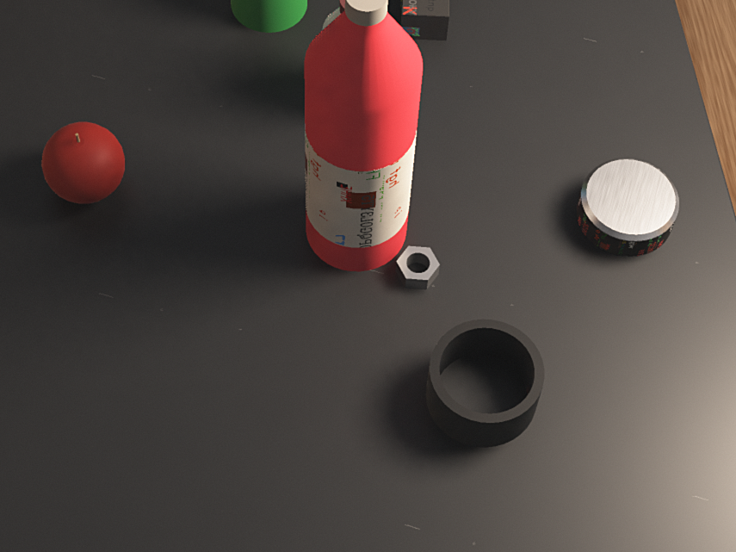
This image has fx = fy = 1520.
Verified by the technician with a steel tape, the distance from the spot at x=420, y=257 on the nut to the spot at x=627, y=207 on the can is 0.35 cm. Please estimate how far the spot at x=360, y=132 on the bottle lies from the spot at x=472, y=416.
24.2 cm
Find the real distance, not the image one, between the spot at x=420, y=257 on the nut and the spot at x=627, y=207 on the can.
It looks closer to 18.3 cm, so I'd double-check that 0.35 cm.
